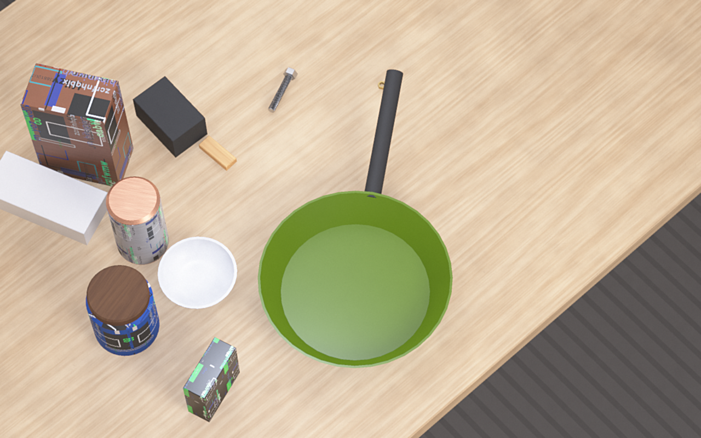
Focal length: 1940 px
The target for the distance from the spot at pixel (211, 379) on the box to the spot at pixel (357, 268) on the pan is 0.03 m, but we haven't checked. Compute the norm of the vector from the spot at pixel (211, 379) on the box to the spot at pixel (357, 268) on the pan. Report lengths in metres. 0.26 m
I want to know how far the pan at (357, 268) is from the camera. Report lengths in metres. 2.43 m
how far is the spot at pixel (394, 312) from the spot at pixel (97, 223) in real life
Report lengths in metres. 0.4 m
